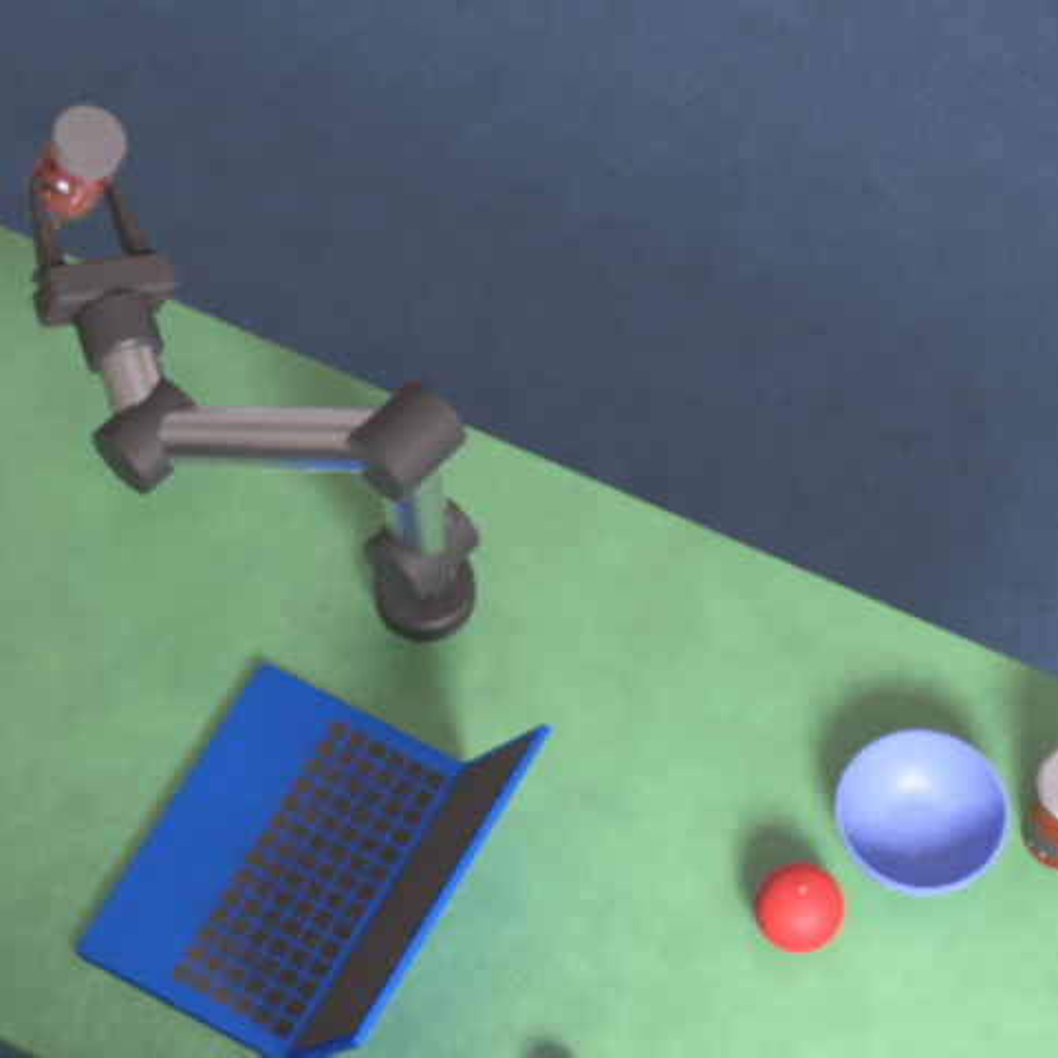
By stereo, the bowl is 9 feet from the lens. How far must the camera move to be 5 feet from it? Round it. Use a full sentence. It works out to 4 feet.
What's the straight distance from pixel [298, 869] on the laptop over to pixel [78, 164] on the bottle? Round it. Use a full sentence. Pixel [298, 869] on the laptop and pixel [78, 164] on the bottle are 2 feet apart.
